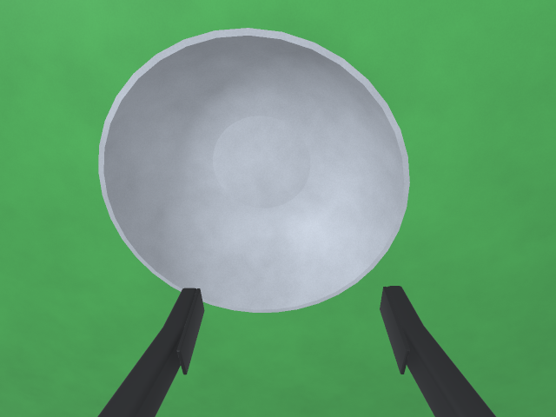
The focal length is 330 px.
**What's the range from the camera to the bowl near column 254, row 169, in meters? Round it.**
0.24 m

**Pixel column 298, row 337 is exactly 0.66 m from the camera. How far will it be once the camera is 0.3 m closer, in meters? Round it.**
0.36 m

